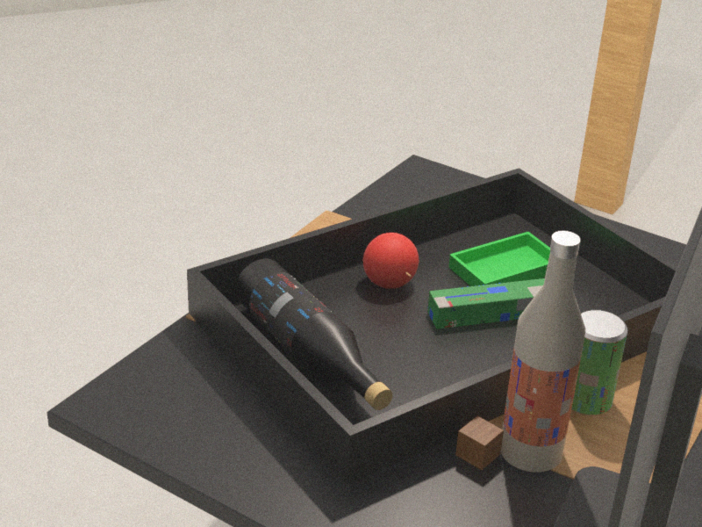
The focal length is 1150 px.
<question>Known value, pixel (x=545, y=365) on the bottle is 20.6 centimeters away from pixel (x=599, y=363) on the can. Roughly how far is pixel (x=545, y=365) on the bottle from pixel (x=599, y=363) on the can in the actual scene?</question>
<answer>20.6 centimeters.</answer>
